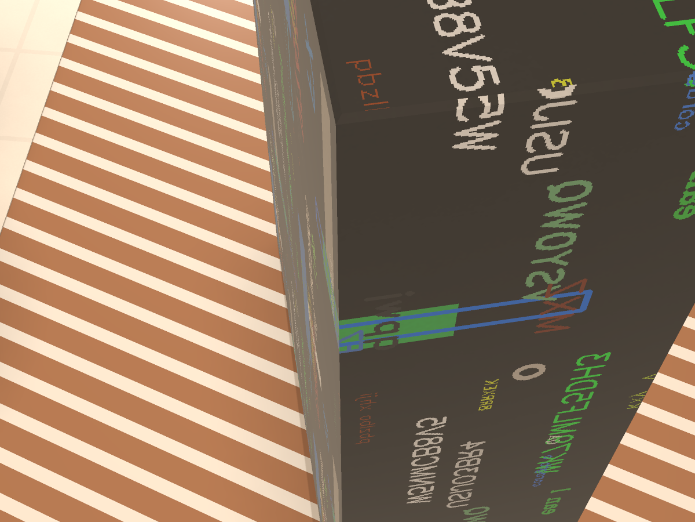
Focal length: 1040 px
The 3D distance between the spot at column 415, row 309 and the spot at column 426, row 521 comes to 0.09 meters.
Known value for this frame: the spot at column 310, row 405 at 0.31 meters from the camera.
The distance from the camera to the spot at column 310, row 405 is 0.31 meters.
